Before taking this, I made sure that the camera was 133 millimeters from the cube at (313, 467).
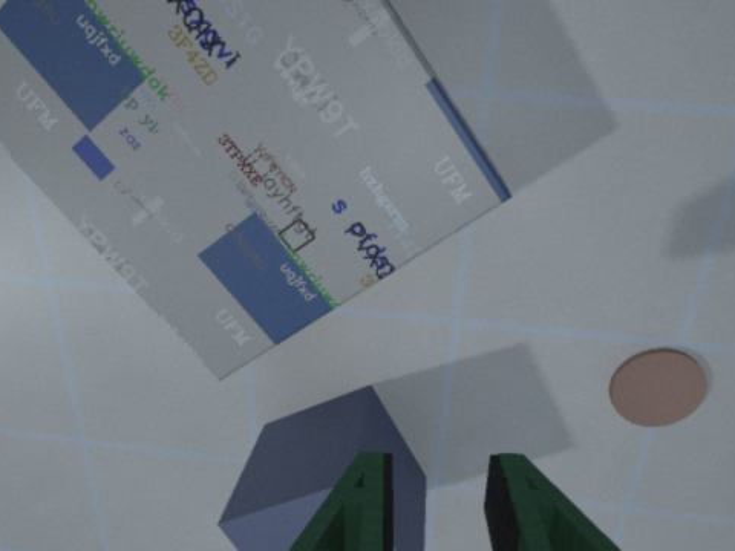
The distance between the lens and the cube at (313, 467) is 133 millimeters.
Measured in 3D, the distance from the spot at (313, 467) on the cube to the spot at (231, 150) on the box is 80 millimeters.
